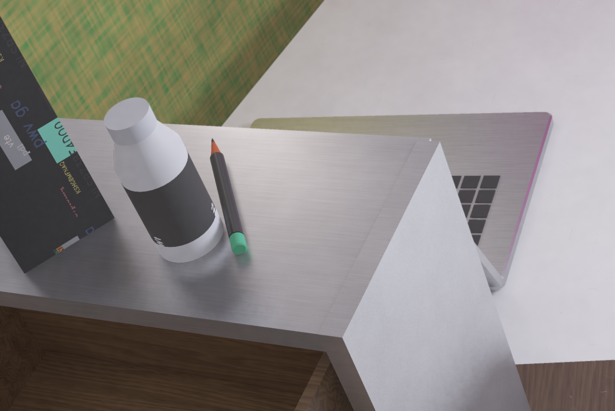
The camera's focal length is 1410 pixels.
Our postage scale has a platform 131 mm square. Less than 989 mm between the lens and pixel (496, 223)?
No
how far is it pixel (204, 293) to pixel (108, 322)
Roughly 161 mm in a straight line.
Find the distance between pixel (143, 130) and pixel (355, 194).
Approximately 148 mm.
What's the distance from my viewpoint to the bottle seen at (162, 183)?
Looks like 876 mm.
